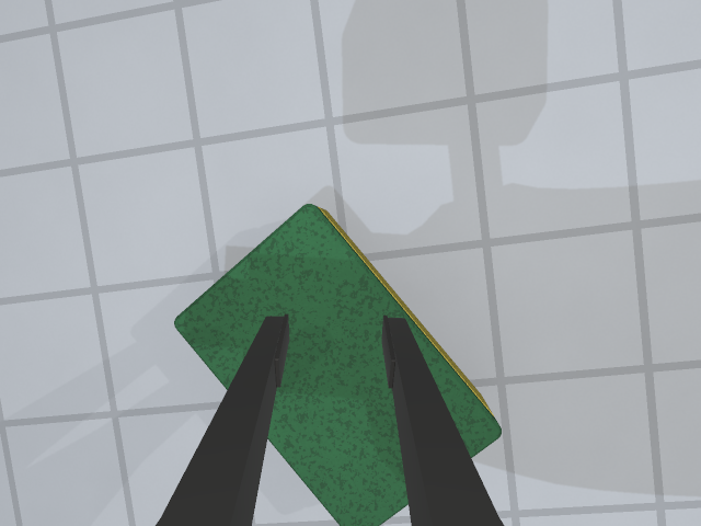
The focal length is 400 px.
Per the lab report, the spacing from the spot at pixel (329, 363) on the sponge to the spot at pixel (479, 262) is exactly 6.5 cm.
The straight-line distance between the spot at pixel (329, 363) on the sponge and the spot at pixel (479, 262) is 6.5 cm.
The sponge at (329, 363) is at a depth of 12.4 cm.
